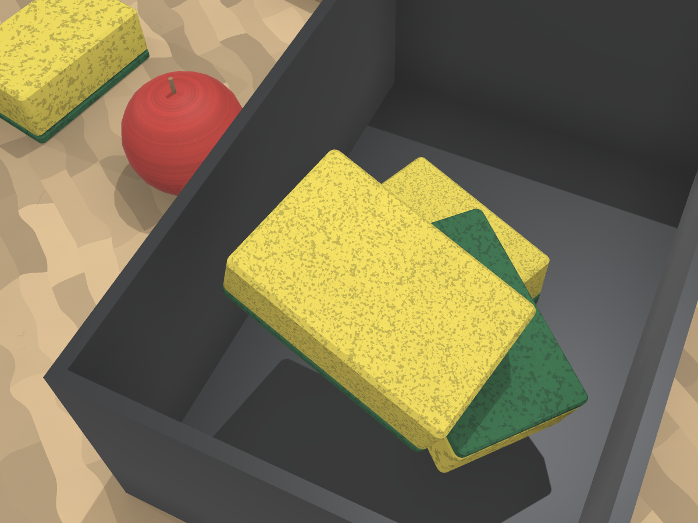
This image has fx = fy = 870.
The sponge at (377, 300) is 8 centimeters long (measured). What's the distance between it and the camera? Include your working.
Actual span = 8.0 cm (as stated)
Edge pixels: (268, 215), (483, 385)
Span in pixels = √((483 − 268)² + (385 − 215)²) = 274 px
Distance from the camera = focal length × actual span / span in pixels = 870 × 8.0 / 274 = 25.4 cm
